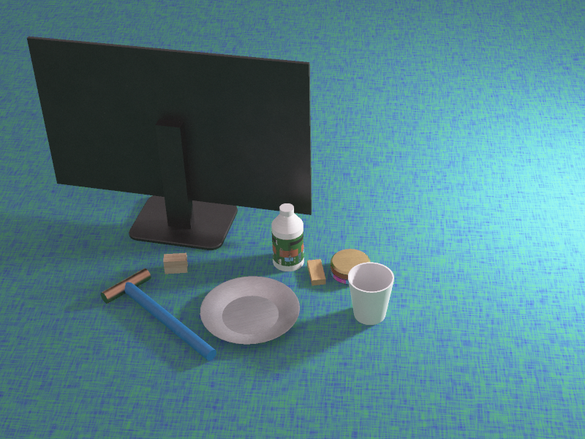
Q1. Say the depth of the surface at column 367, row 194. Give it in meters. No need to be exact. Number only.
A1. 2.3

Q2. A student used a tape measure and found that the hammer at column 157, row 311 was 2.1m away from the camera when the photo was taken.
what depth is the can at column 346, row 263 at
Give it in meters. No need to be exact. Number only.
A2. 2.2

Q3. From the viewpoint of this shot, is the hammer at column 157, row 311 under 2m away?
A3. no

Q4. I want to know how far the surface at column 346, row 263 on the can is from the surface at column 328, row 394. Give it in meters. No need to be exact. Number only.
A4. 0.4

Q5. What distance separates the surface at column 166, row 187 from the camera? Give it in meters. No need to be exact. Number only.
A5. 2.3

